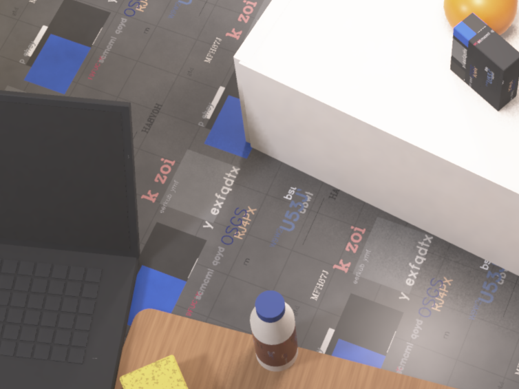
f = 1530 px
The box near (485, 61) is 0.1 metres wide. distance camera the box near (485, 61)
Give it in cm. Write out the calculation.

Real size ~ 10.0 cm (your figure)
Opposite edges: (453, 33), (517, 89)
Size in the image = sqrt((517 - 453)**2 + (89 - 33)**2) = 85 px
Depth = focal length * real size / size in the image = 1530 * 10.0 / 85 = 180.0 cm
